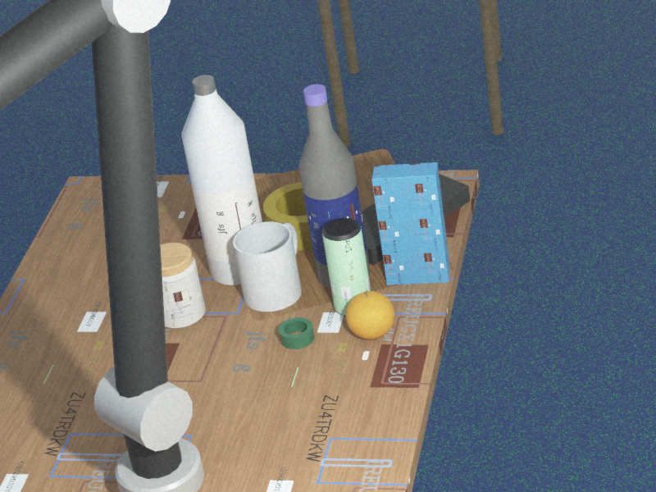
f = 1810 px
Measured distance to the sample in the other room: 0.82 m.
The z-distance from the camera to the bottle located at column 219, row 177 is 2.5 m.
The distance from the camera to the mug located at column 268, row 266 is 2.49 m.
